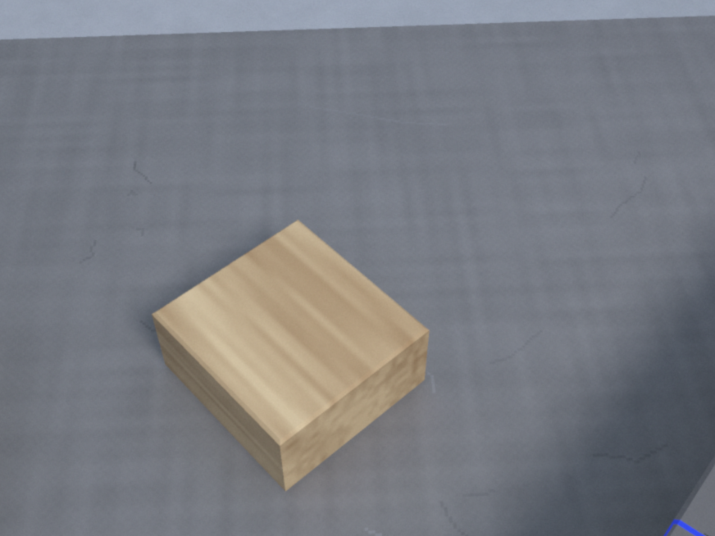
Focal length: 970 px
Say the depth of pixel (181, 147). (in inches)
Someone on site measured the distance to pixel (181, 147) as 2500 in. About 10.4 in, going by the photo. Is 2500 in a typo?
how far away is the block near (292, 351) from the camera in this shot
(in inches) 7.7 in.
